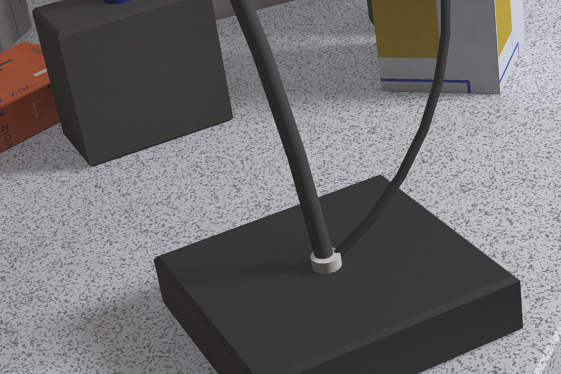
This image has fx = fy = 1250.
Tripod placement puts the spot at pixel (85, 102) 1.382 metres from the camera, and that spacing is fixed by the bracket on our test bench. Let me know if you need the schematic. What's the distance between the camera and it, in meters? 1.382 metres.
